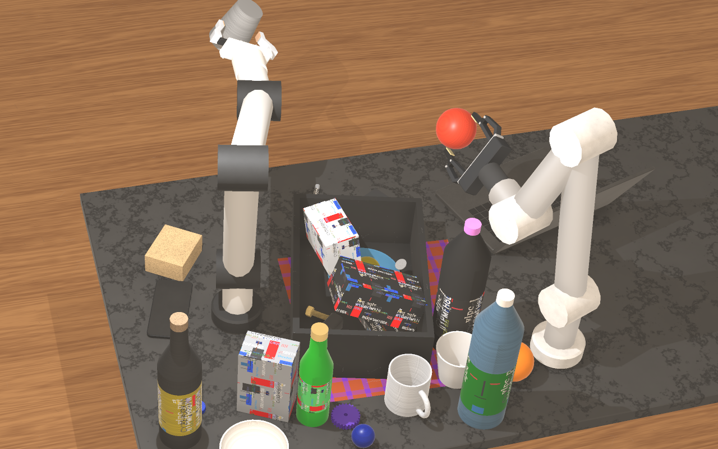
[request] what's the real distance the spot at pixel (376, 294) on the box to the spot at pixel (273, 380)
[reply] 0.26 m
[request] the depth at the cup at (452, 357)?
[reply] 2.67 m
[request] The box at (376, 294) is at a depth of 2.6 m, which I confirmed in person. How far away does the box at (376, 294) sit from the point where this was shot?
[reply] 2.6 m
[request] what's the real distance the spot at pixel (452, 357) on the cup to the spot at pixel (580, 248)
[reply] 0.34 m
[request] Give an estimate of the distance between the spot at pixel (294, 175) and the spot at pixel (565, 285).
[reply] 0.74 m
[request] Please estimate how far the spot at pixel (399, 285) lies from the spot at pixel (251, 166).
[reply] 0.49 m
